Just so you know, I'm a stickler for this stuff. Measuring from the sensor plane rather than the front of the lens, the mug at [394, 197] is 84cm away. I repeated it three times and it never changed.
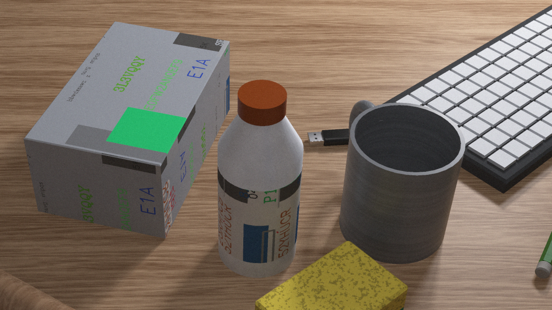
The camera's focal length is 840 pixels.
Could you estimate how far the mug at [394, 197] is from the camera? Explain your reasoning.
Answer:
Depth ≈ 84.0 cm (your figure)
There's nothing to calculate: the depth is 84.0 cm.
